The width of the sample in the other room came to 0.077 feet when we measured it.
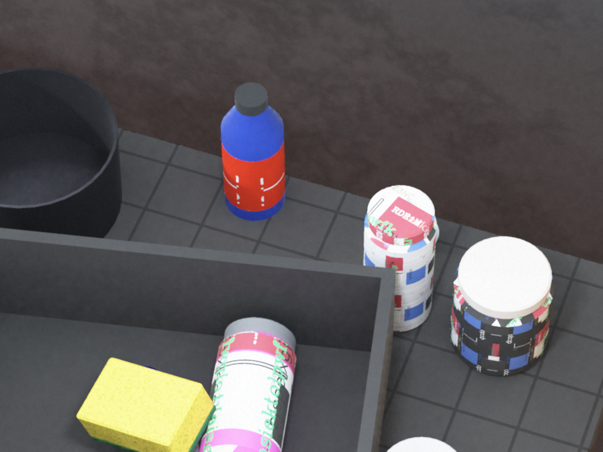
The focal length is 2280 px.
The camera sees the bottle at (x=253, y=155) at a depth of 6.9 feet.
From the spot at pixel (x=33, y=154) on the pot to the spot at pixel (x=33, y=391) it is 0.9 feet.
